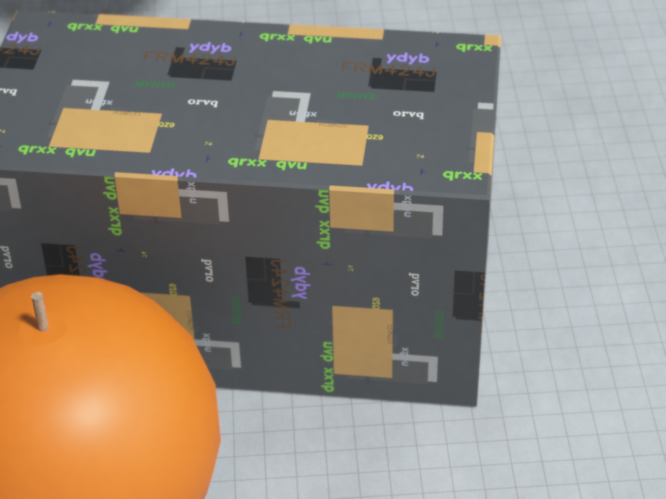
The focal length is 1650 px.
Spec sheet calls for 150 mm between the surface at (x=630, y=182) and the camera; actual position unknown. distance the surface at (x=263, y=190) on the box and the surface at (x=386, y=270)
39 mm
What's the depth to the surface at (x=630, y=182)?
515 mm
